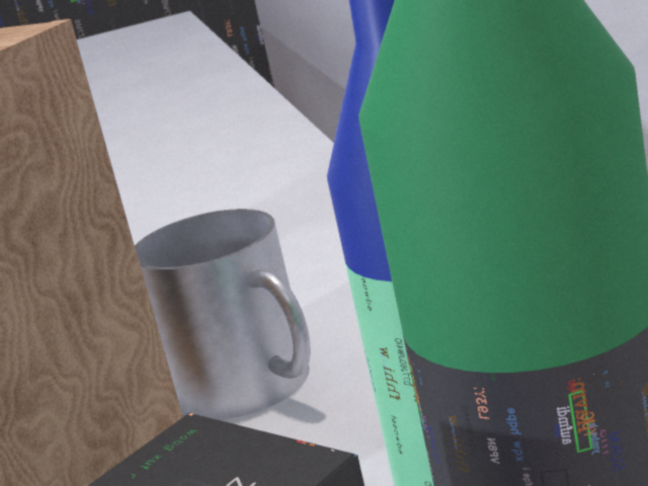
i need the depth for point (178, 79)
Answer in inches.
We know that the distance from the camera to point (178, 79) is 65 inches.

65 inches.

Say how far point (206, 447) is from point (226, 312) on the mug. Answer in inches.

14.3 inches.

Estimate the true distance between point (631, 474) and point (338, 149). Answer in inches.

6.9 inches.

